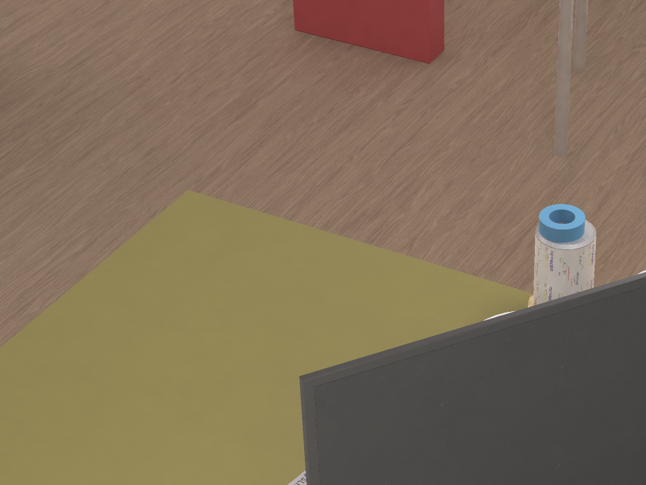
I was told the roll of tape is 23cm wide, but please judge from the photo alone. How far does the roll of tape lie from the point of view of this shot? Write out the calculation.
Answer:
Real span ≈ 5.4 cm
Edges: (539, 223), (584, 223)
Span in the image = 584 - 539 = 45 px
Focal length ≈ 1760 px
Distance from the camera = focal length · real span / span in the image = 1760 · 5.4 / 45 = 211.2 cm
